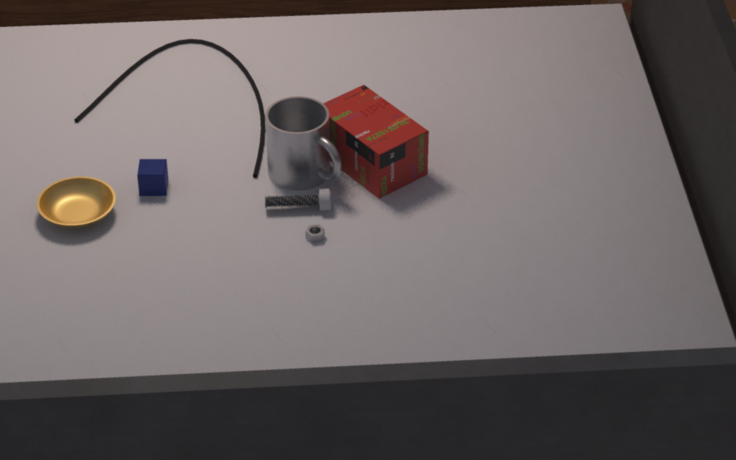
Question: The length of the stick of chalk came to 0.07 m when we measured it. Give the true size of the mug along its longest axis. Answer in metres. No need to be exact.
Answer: Around 0.1 m, longest side.

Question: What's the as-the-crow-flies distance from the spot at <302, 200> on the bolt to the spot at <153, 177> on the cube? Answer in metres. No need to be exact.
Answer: Roughly 0.2 m.

